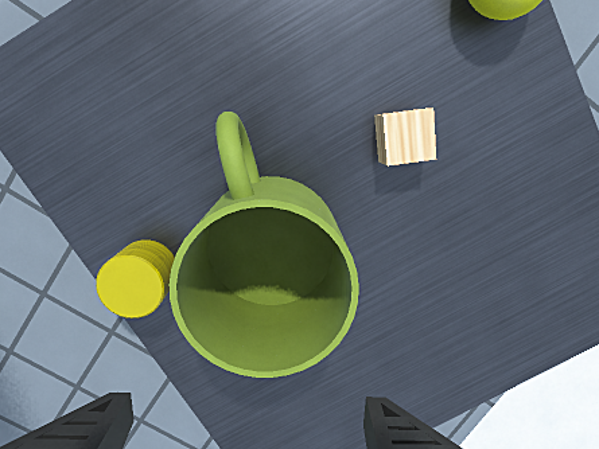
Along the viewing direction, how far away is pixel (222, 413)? That's 31.4 centimetres.
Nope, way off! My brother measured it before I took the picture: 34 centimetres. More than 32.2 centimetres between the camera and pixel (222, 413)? Yes.
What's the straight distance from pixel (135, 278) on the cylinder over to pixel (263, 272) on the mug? Straight line: 7.9 centimetres.
